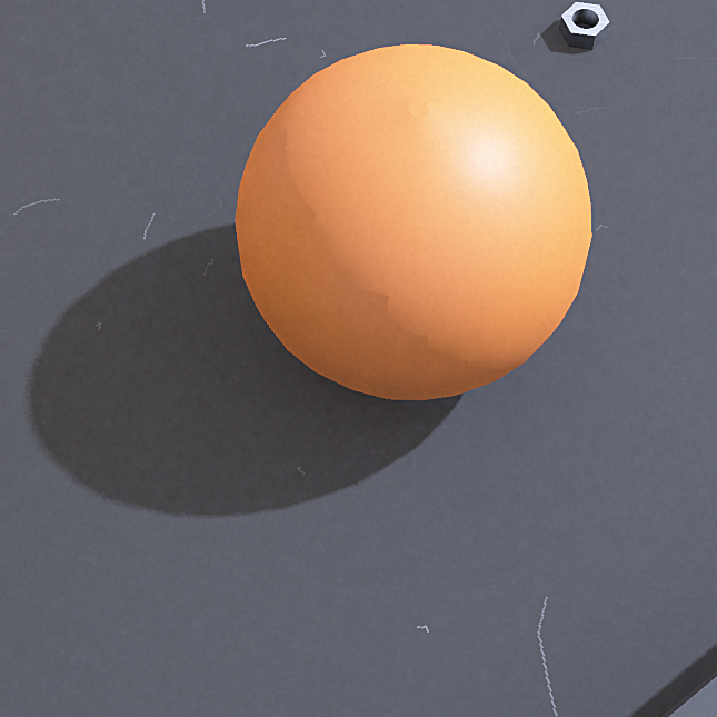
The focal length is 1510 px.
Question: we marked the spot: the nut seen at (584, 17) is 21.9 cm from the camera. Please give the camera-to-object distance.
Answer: 21.9 cm.

